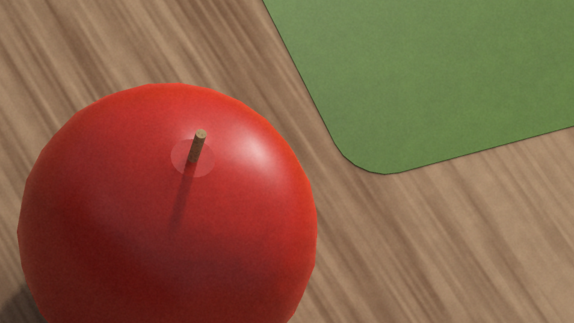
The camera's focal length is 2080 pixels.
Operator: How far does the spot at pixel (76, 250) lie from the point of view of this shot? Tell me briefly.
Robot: Depth: 470 mm.
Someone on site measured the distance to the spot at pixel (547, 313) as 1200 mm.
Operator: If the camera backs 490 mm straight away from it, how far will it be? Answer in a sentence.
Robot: Going by the figure you gave, it's 1690 mm.
